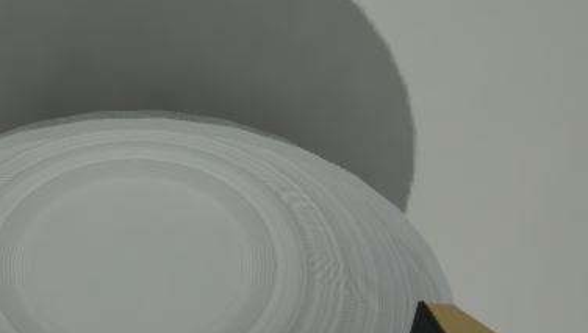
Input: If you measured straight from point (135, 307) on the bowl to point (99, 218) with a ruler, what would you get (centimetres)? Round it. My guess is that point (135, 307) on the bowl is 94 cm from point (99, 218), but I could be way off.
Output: The 3D distance between point (135, 307) on the bowl and point (99, 218) comes to 4 cm.
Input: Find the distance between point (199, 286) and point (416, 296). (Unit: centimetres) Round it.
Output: Taking depth into account, point (199, 286) and point (416, 296) are 8 cm apart.
